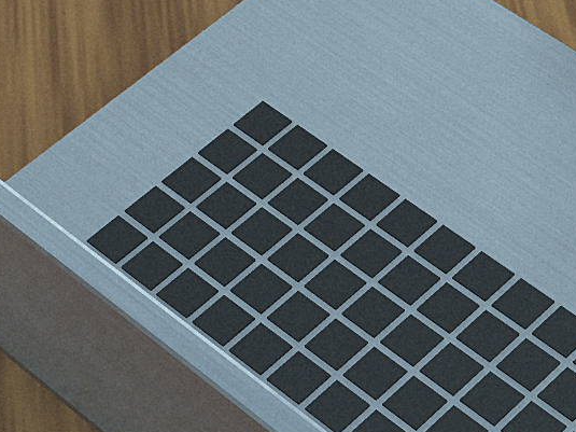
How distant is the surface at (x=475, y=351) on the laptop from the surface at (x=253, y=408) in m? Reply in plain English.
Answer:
The 3D distance between the surface at (x=475, y=351) on the laptop and the surface at (x=253, y=408) comes to 0.274 meters.
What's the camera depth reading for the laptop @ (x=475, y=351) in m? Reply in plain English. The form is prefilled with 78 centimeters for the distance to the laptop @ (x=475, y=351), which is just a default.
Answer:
The distance between the lens and the laptop @ (x=475, y=351) is 0.744 meters.
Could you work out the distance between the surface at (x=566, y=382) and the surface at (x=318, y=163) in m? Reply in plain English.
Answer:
Straight-line distance, the surface at (x=566, y=382) to the surface at (x=318, y=163): 0.137 meters.
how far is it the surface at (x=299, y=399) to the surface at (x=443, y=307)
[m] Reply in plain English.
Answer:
The 3D distance between the surface at (x=299, y=399) and the surface at (x=443, y=307) comes to 0.063 meters.
